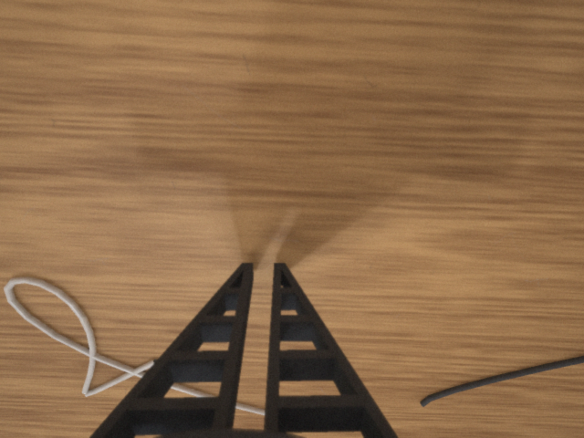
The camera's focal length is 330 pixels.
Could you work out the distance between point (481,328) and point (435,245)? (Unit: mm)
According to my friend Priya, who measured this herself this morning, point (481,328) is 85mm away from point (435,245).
85mm
